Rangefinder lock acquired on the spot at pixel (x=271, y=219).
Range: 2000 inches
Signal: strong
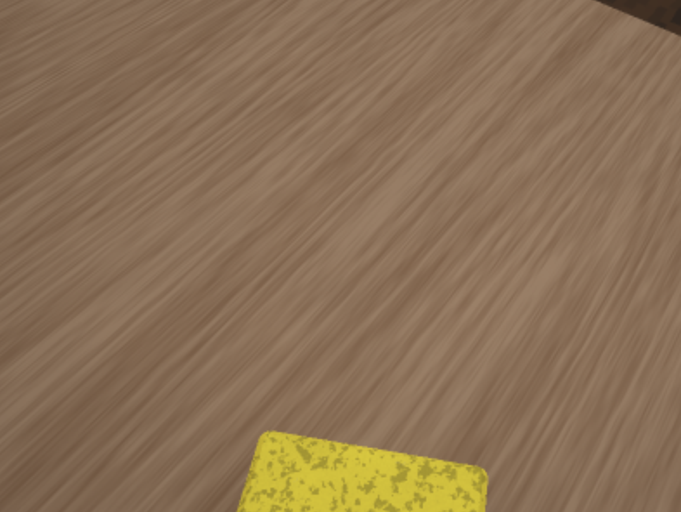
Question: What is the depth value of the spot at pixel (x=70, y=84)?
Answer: ~13 inches

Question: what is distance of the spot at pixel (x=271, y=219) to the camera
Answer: About 11 inches, going by the photo. Is 2000 inches a typo?

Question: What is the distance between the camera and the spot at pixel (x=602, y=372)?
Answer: ~9.2 inches

